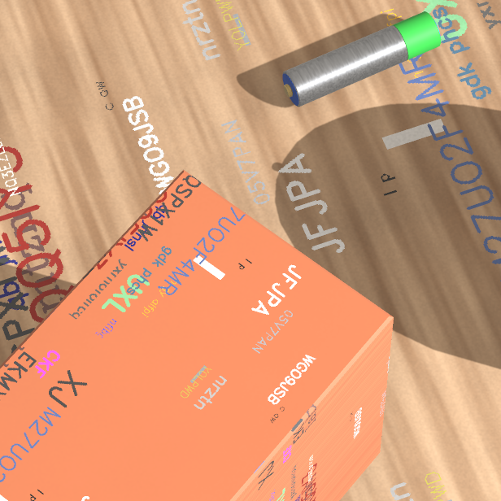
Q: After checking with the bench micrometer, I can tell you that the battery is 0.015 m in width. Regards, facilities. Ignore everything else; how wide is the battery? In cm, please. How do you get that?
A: Physical size = 1.5 cm, as given
Answer: 1.5 cm
